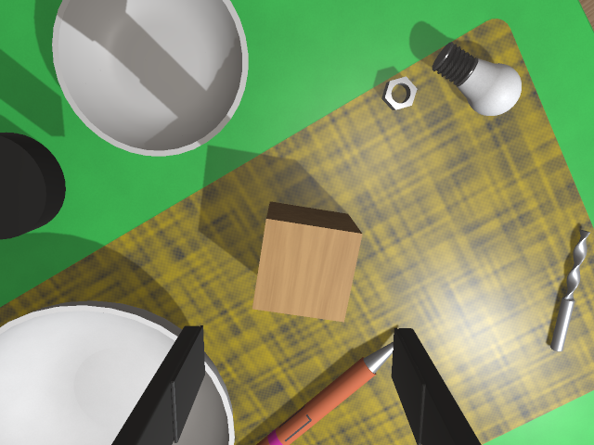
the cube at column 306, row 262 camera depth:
210 mm
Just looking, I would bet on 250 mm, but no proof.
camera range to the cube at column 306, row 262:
210 mm
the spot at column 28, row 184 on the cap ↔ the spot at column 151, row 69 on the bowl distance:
92 mm
